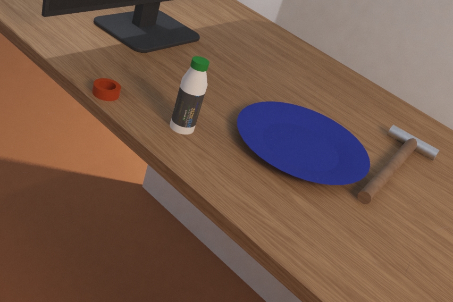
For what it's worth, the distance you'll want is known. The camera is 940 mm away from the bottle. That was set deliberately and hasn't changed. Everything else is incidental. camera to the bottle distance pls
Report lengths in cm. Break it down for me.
Distance from the camera: about 94.0 cm (as stated)
So the depth is 94.0 cm.
